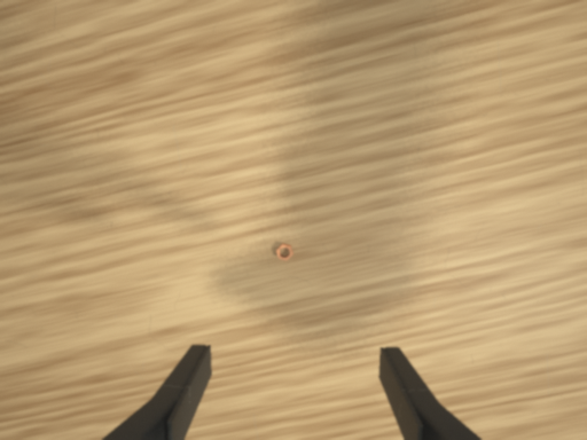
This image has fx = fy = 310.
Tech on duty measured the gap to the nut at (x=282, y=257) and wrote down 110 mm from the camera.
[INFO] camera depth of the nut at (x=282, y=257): 110 mm.
